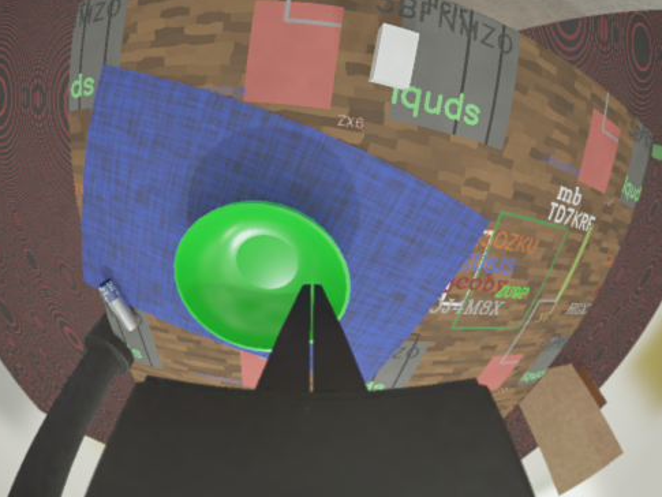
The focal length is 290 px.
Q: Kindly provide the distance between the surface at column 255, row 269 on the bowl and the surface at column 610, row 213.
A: The distance from the surface at column 255, row 269 on the bowl to the surface at column 610, row 213 is 47.7 cm.
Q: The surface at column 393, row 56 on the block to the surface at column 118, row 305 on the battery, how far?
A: From the surface at column 393, row 56 on the block to the surface at column 118, row 305 on the battery it is 38.8 cm.
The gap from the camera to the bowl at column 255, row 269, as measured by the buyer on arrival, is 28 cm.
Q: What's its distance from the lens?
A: The bowl at column 255, row 269 is at a depth of 28 cm.
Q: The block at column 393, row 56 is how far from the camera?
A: The camera depth at the block at column 393, row 56 is 18.1 cm.
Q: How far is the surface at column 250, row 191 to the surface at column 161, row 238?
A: The direct distance between the surface at column 250, row 191 and the surface at column 161, row 238 works out to 11.3 cm.
